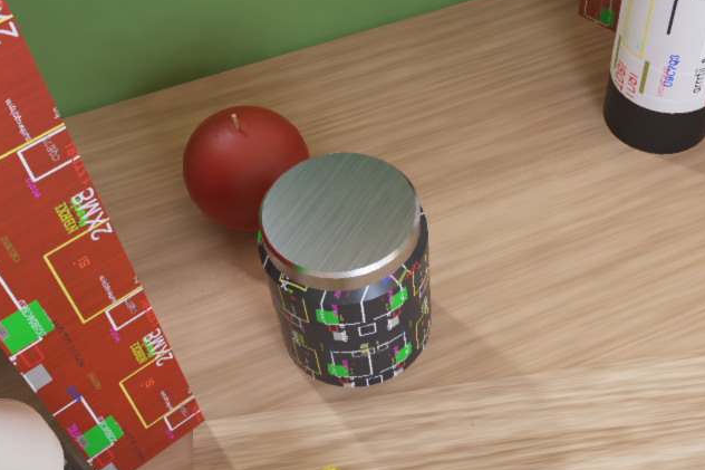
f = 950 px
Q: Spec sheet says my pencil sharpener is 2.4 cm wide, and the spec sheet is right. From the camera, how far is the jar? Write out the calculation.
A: Physical size ≈ 8.3 cm
Edge pixels: (264, 273), (428, 265)
Size in the image = √((428 - 264)² + (273 - 265)²) = 164 px
Depth = focal length · physical size / size in the image = 950 · 8.3 / 164 = 48.1 cm
